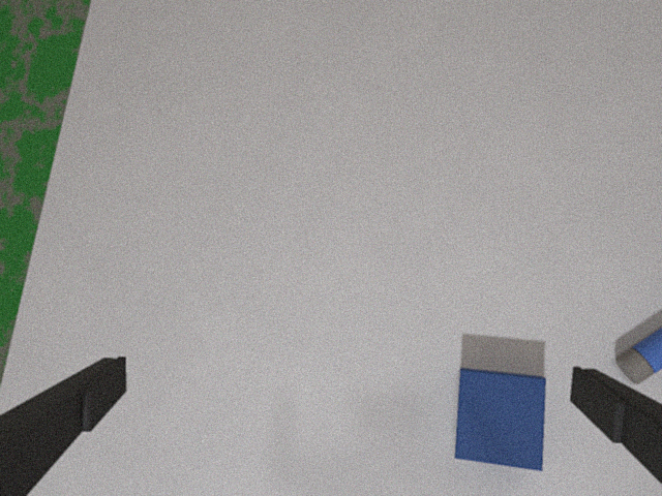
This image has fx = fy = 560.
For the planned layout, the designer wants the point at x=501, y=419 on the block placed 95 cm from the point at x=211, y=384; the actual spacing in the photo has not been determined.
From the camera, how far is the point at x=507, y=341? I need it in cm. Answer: around 36.1 cm
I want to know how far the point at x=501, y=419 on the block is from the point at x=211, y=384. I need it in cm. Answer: around 20 cm
